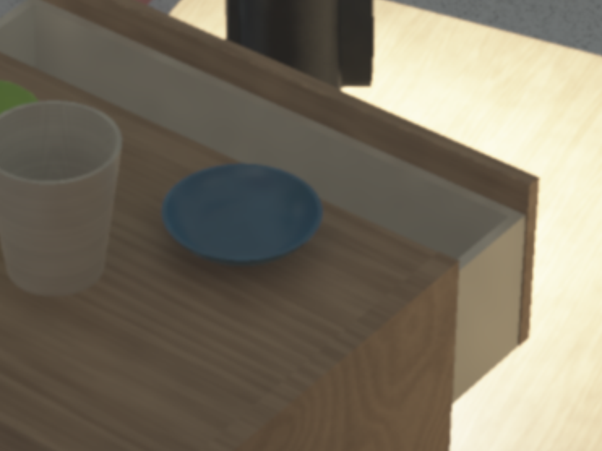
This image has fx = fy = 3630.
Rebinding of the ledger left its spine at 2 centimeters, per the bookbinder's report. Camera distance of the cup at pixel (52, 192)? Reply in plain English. The cup at pixel (52, 192) has a depth from the camera of 220 centimeters.
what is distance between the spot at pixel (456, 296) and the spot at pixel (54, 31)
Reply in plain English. The segment joining the spot at pixel (456, 296) and the spot at pixel (54, 31) has a length of 44 centimeters.
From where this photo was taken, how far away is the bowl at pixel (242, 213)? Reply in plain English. The z-distance from the camera to the bowl at pixel (242, 213) is 233 centimeters.
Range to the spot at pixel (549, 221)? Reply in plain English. The spot at pixel (549, 221) has a depth from the camera of 314 centimeters.
